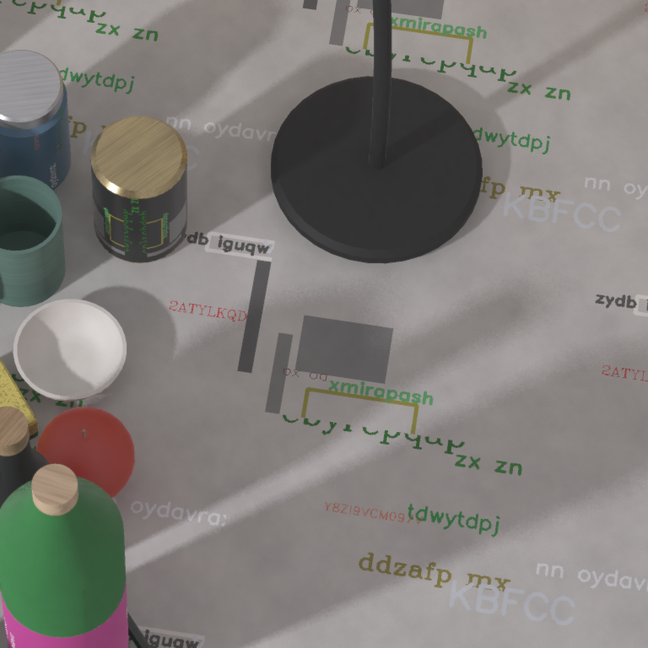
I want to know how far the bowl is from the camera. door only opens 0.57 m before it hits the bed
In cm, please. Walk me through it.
True size ≈ 8.6 cm
Edges: (13, 349), (126, 349)
Size in pixels = 126 - 13 = 113 px
Focal length ≈ 3100 px
Depth = focal length · true size / size in pixels = 3100 · 8.6 / 113 = 235.9 cm
